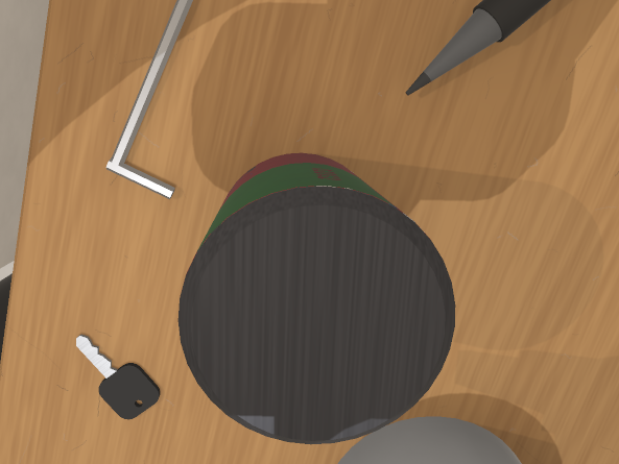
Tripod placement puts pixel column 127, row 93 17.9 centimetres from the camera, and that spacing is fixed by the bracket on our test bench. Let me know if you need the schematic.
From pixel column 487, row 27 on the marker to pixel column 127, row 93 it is 12.3 centimetres.
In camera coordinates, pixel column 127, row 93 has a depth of 17.9 centimetres.
